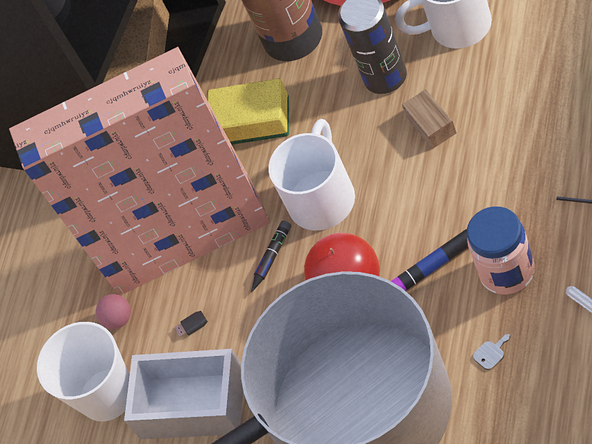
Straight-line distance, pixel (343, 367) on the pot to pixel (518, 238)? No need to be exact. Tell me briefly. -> 24 cm or so.
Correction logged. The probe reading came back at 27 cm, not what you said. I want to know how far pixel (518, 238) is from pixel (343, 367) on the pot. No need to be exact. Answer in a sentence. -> It's 27 cm.
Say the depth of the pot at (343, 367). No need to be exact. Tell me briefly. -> Depth: 204 cm.
